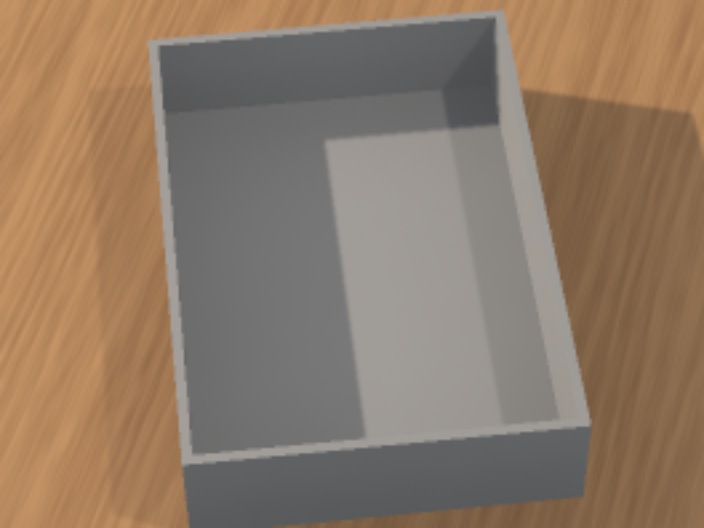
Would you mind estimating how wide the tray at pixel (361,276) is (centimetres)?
9.9 centimetres
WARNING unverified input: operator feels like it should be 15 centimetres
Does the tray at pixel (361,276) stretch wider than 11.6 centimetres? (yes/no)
no
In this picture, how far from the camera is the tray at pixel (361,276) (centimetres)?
62.2 centimetres
